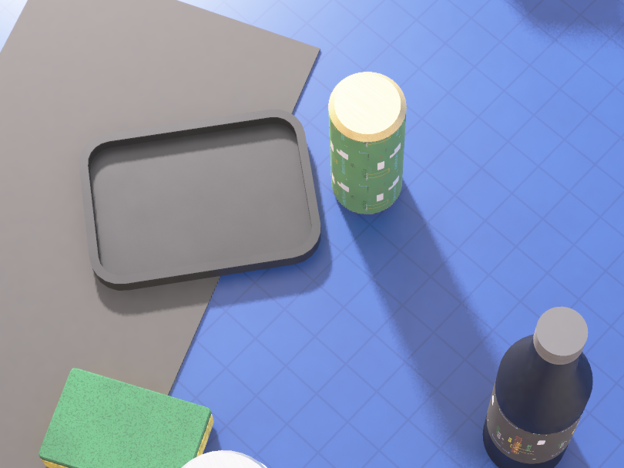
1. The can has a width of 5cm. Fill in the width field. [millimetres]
50mm
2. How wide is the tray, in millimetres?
165mm
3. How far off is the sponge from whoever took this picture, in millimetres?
1113mm
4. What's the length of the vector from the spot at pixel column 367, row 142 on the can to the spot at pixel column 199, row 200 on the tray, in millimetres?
172mm
